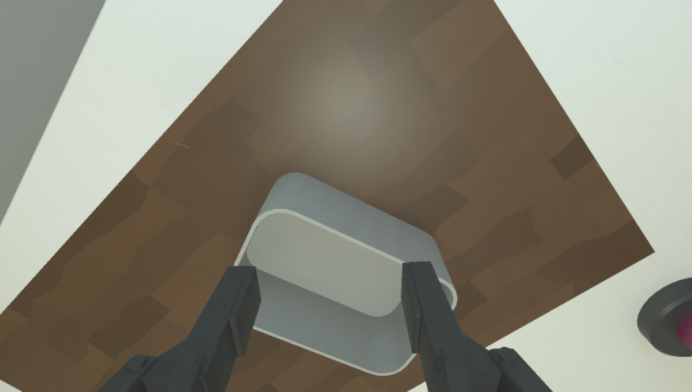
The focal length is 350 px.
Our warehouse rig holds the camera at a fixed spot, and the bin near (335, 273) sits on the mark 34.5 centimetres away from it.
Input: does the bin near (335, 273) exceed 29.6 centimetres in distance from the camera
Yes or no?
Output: yes
